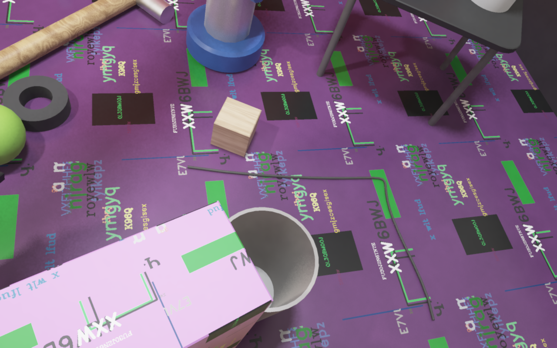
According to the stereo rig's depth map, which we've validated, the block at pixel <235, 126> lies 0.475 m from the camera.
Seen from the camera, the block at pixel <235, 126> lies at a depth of 0.475 m.
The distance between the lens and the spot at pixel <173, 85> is 0.538 m.
